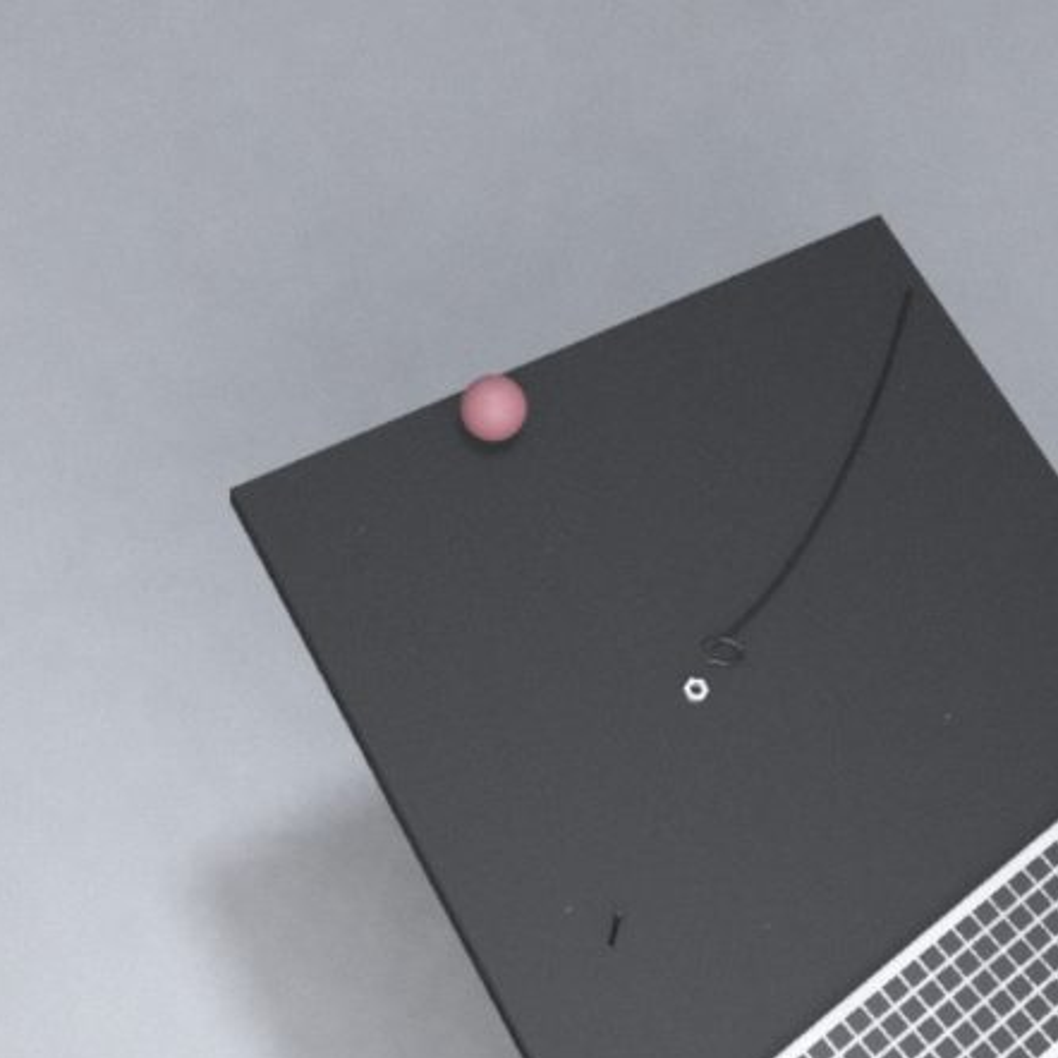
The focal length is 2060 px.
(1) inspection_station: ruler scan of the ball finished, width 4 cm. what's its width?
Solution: 4 cm
